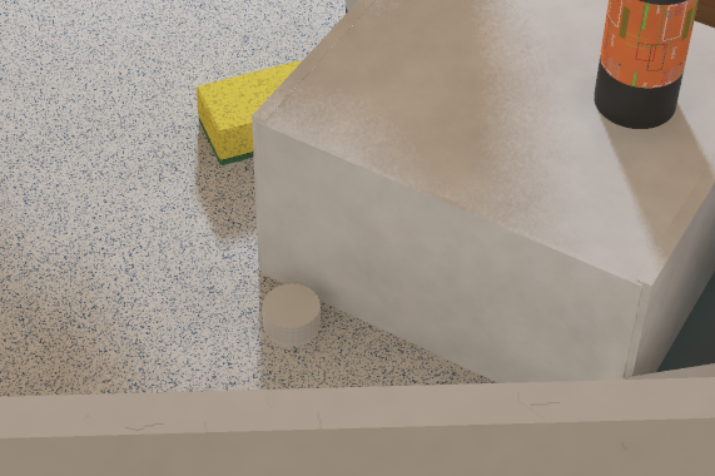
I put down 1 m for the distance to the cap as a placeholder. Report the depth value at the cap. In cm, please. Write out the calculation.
Physical size: about 4.2 cm
Opposite edges: (263, 315), (319, 315)
Size in pixels = 319 - 263 = 56 px
Focal length: about 1660 px
Distance from the camera = focal length * physical size / size in pixels = 1660 * 4.2 / 56 = 124.5 cm
